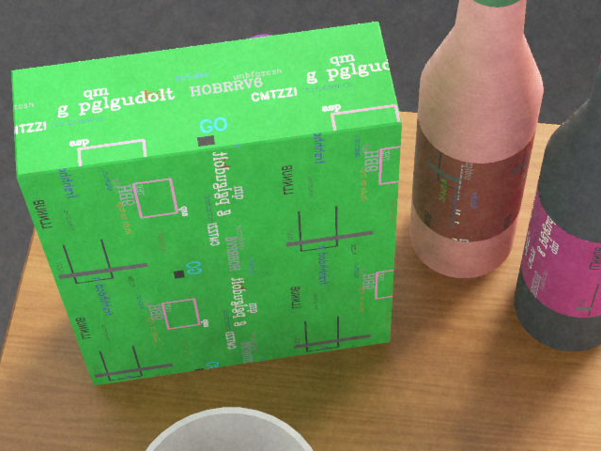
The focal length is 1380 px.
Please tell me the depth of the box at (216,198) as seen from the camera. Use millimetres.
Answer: 610 mm.
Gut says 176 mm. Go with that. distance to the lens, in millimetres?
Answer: 610 mm.
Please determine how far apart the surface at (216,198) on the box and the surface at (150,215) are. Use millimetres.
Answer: 31 mm.
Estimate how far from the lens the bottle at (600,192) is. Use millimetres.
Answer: 625 mm.
